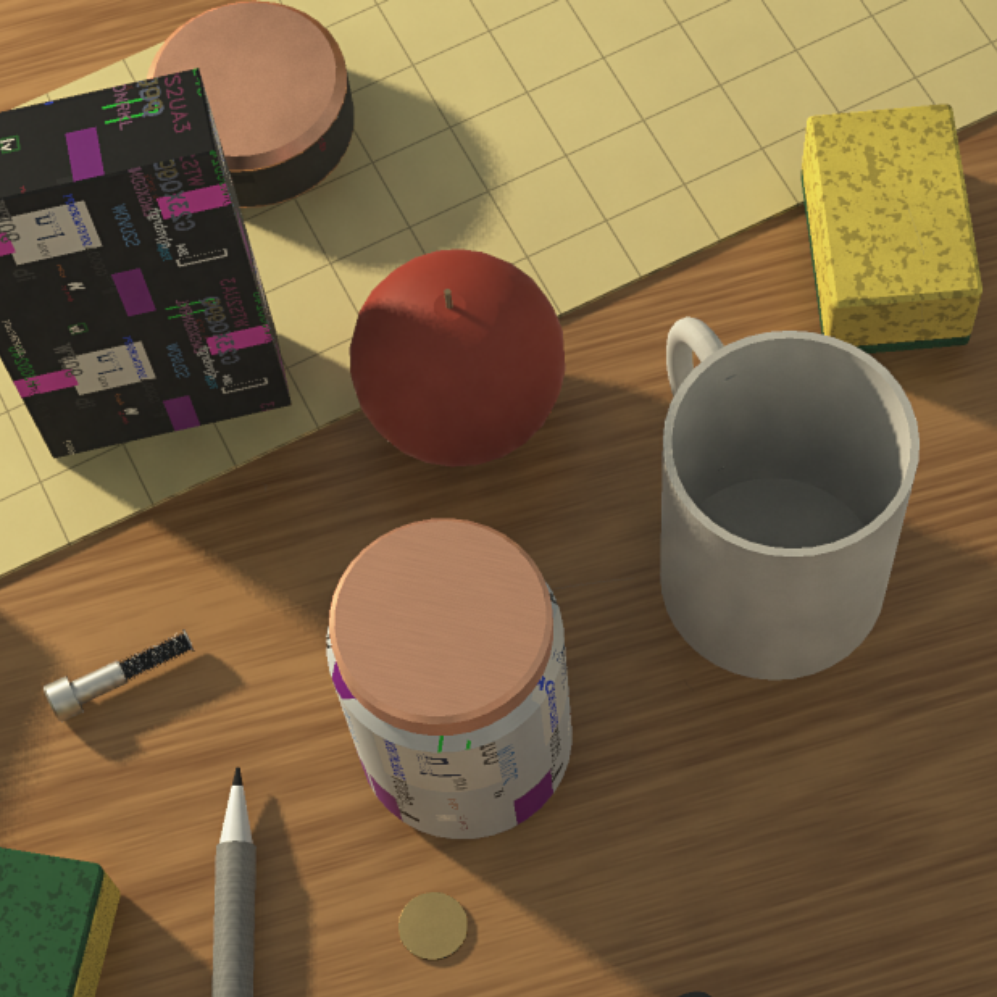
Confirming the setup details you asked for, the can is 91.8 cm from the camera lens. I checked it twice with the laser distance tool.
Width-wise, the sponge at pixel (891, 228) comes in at 6.2 cm.
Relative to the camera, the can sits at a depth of 91.8 cm.
